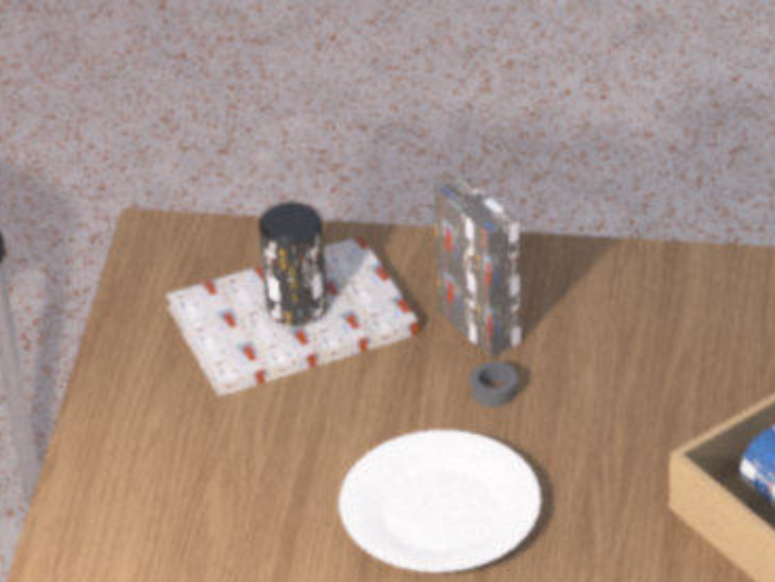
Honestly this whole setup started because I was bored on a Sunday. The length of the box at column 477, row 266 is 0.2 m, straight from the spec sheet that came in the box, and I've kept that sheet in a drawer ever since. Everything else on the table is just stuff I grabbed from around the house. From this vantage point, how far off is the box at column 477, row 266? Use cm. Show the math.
Actual span = 20.0 cm (as stated)
Endpoints: (474, 186), (481, 346)
Span in pixels = √((481 − 474)² + (346 − 186)²) = 160 px
Focal length ≈ 3200 px
Depth = focal length × actual span / span in pixels = 3200 × 20.0 / 160 = 400.0 cm
